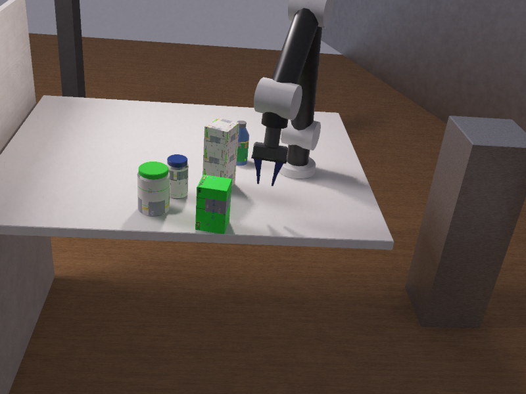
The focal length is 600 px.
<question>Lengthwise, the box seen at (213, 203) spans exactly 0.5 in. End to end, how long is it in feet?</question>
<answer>Roughly 0.5 ft. The 0.5 in figure must have the wrong number or unit.</answer>
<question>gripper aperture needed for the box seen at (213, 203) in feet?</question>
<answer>0.3 ft</answer>
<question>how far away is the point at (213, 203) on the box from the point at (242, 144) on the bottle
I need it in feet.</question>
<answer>1.3 ft</answer>
